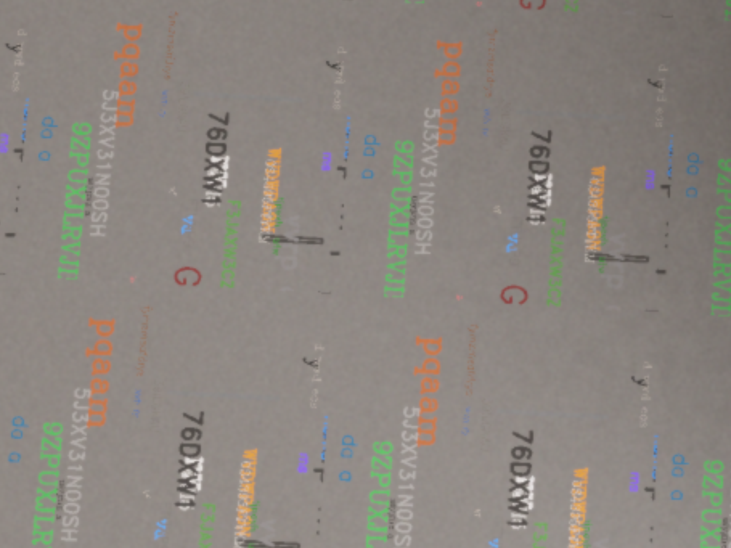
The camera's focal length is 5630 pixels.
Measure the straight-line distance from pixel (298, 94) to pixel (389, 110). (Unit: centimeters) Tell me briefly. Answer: Around 1.8 centimeters, point to point.
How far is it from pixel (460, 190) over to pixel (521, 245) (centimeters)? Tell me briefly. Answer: About 1.6 centimeters apart.
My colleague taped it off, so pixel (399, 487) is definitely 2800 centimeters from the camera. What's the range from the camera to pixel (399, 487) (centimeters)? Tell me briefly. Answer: It looks closer to 105.9 centimeters, so I'd double-check that 2800 centimeters.
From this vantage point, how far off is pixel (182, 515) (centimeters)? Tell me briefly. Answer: Somewhere near 105.8 centimeters.
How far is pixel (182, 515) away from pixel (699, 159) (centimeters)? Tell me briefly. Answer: My estimate is 12.3 centimeters.
